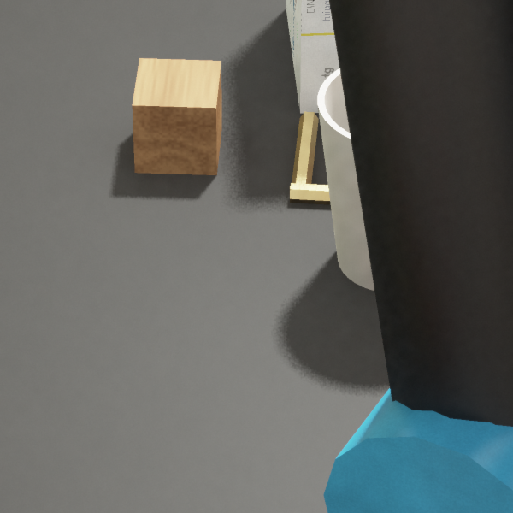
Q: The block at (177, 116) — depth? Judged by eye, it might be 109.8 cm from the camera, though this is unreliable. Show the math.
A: Real size ≈ 4.2 cm
Edge pixels: (133, 115), (222, 118)
Size in the image = √((222 − 133)² + (118 − 115)²) = 89 px
Focal length ≈ 2400 px
Depth = focal length × real size / size in the image = 2400 × 4.2 / 89 = 113.3 cm
